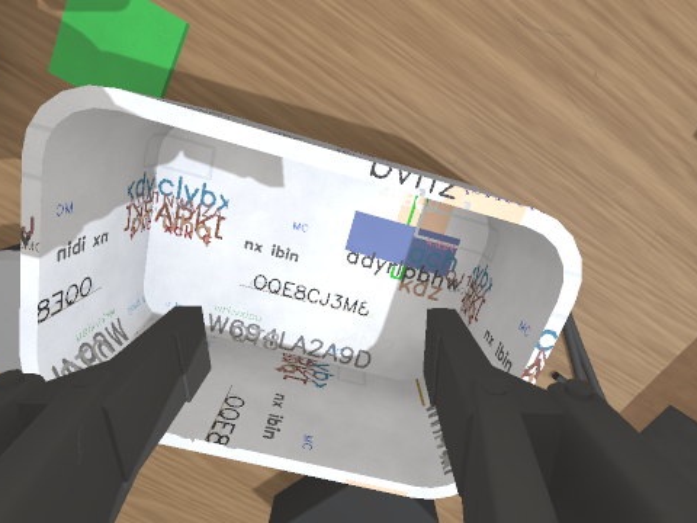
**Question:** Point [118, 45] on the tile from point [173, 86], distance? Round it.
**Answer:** Straight-line distance, point [118, 45] on the tile to point [173, 86]: 3 cm.

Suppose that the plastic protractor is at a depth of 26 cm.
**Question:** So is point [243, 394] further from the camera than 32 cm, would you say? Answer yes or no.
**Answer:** No

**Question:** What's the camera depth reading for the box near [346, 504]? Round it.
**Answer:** The depth of the box near [346, 504] is 26 cm.

